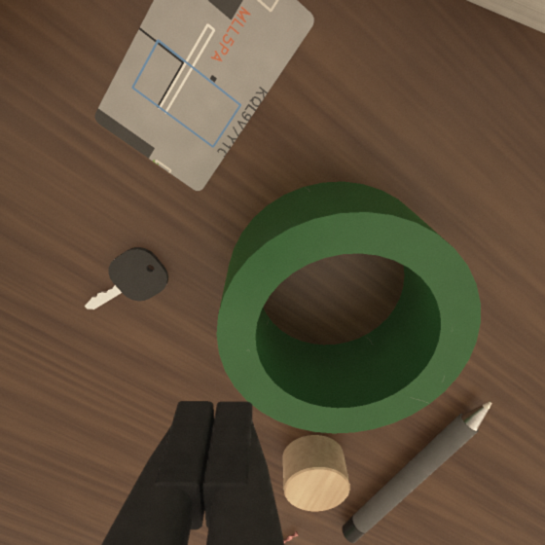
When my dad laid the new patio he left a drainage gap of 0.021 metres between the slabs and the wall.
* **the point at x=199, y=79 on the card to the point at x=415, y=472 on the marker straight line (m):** 0.257
